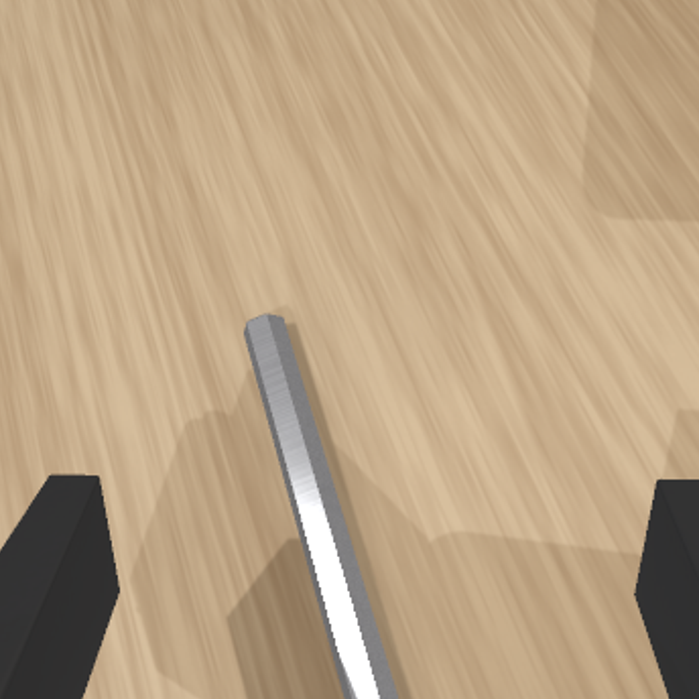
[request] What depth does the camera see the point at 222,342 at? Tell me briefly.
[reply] About 14.3 centimetres from the camera.
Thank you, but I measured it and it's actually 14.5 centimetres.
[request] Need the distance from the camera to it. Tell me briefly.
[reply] The depth is 14.5 centimetres.
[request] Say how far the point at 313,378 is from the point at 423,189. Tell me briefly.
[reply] Straight line: 3.6 centimetres.
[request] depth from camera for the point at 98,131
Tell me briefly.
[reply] Depth: 16.9 centimetres.
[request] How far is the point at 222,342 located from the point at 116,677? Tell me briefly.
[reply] I get 5.2 centimetres.
